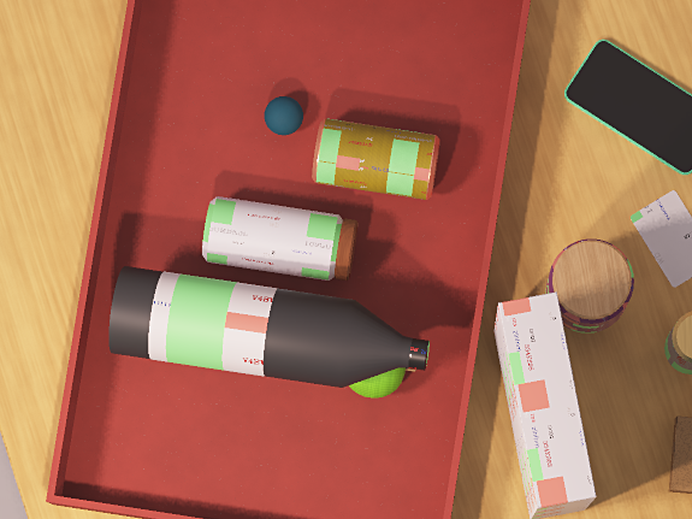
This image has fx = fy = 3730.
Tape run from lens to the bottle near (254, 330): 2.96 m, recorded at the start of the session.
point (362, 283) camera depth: 3.08 m
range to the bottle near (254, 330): 2.96 m
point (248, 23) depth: 3.1 m
